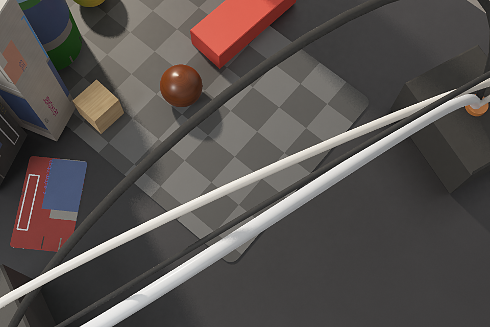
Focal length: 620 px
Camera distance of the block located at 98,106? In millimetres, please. 559
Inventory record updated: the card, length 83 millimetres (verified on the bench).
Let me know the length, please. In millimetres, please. 83
